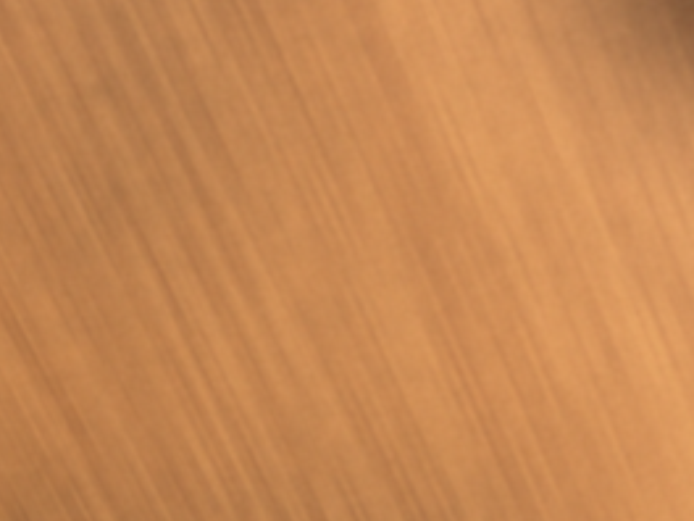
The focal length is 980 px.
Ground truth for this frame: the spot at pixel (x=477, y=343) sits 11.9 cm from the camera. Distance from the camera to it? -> The answer is 11.9 cm.
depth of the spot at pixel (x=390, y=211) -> The depth is 11.7 cm.
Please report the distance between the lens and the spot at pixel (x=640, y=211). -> The camera is 11.1 cm from the spot at pixel (x=640, y=211).
